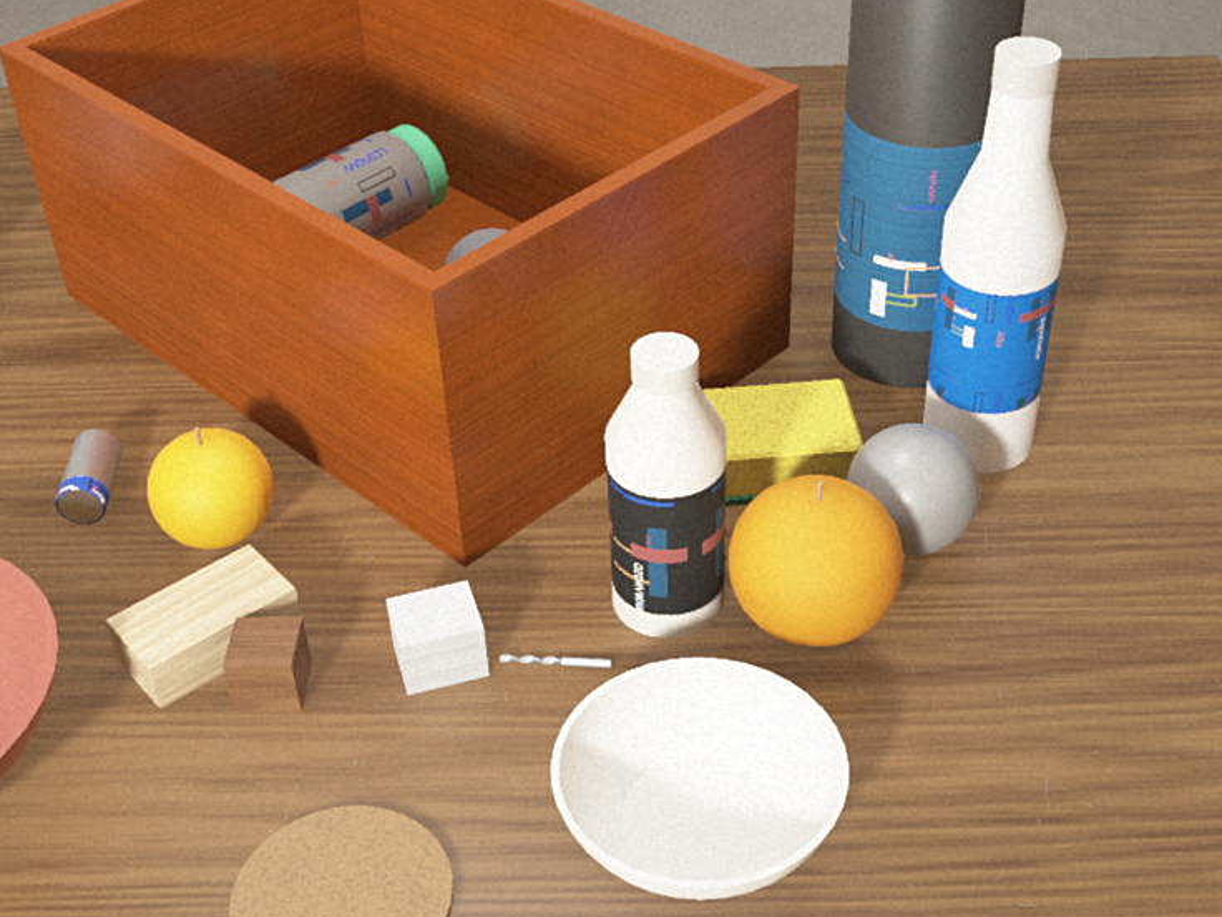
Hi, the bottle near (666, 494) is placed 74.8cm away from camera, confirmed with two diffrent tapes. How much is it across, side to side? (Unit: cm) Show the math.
Depth ≈ 74.8 cm (from the question)
Edges: (608, 485), (724, 485)
Size in pixels = 724 − 608 = 116 px
Focal length ≈ 1690 px
True size = depth × size in pixels ÷ focal length = 74.8 × 116 ÷ 1690 = 5.1 cm
